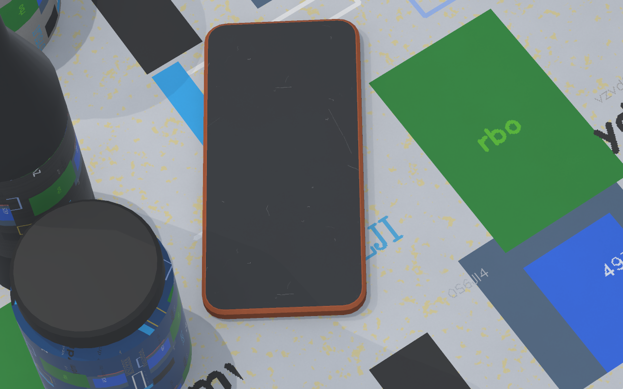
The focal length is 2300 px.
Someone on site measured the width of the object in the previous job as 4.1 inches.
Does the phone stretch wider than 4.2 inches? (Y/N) N
